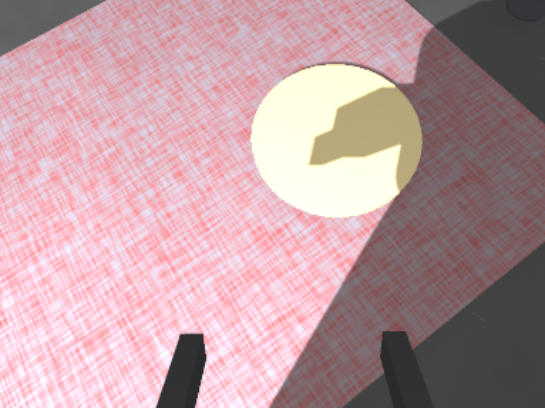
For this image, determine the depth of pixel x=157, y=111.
24.5 cm.
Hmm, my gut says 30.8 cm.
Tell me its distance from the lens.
24.5 cm.
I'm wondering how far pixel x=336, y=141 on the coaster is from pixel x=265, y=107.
4.8 cm.
